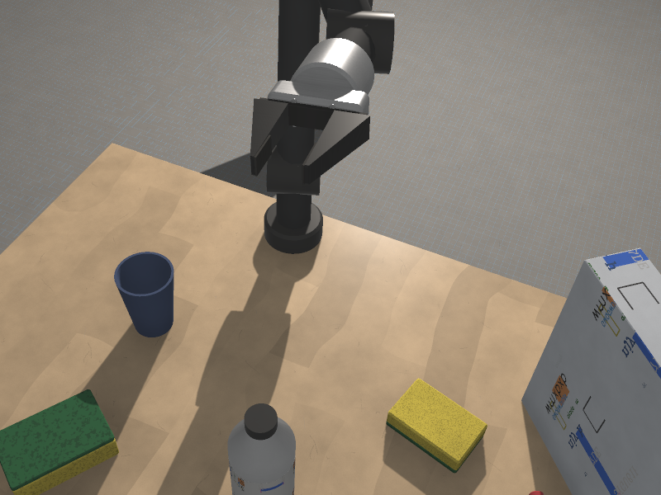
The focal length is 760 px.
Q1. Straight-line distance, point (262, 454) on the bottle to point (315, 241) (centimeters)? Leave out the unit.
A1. 39.3

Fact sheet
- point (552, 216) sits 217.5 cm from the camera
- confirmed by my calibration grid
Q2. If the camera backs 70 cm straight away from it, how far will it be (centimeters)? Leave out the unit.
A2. 287.5

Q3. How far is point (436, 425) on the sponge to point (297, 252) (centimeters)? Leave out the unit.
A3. 31.2

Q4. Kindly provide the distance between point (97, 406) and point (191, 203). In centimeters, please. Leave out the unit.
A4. 36

